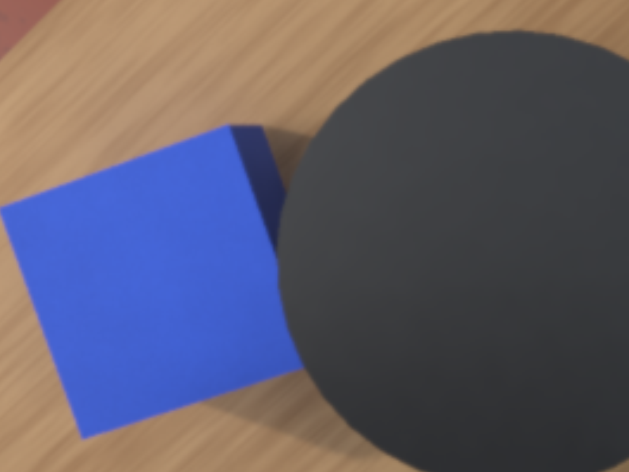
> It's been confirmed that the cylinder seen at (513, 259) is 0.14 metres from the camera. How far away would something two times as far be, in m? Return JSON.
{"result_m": 0.28}
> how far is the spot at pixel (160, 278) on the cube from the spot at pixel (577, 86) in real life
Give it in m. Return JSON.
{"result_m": 0.079}
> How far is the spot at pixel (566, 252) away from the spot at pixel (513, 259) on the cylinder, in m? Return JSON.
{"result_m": 0.007}
